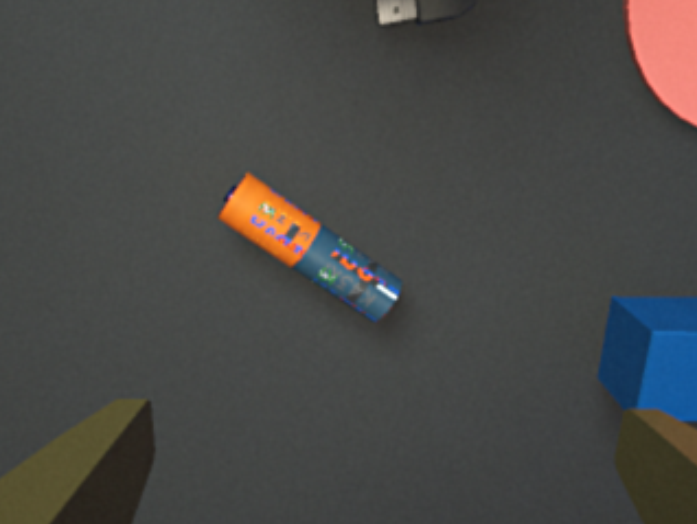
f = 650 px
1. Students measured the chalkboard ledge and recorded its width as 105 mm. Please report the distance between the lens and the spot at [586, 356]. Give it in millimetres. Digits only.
249
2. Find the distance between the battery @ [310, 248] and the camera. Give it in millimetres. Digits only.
213
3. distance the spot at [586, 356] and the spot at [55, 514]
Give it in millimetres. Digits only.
217
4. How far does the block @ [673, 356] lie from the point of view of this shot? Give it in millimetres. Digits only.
212
